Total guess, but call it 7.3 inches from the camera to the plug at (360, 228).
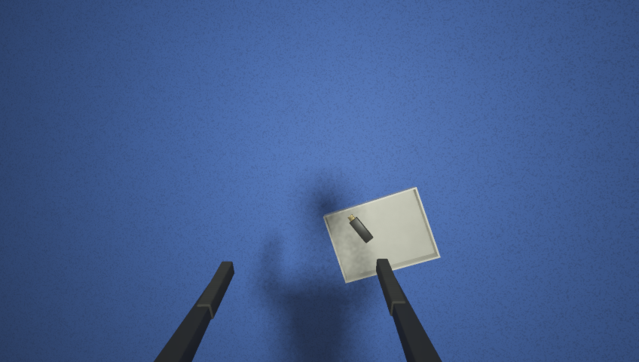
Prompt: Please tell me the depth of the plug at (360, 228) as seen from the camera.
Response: 12.9 inches

